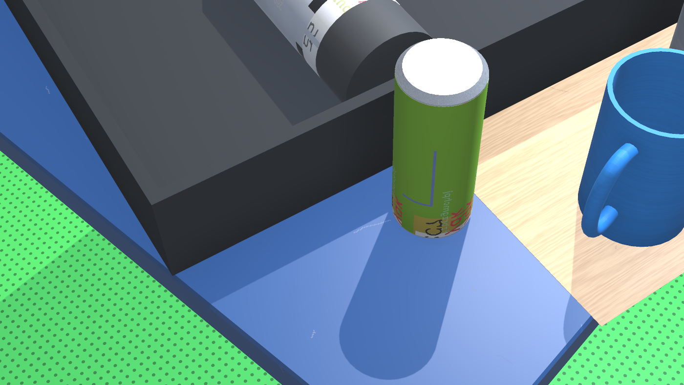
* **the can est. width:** 51 mm.
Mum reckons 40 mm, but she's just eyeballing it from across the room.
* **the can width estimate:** 51 mm.
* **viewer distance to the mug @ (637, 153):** 571 mm.
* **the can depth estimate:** 559 mm.
